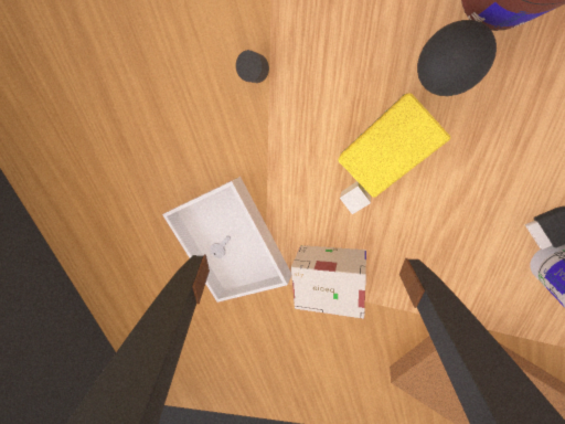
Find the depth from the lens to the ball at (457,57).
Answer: 205mm
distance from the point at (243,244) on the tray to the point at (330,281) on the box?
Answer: 147mm
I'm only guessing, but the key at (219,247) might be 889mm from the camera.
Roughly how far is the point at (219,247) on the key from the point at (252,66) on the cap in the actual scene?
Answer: 255mm
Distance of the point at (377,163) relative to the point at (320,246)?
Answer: 142mm
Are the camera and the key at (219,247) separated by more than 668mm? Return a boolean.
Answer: false
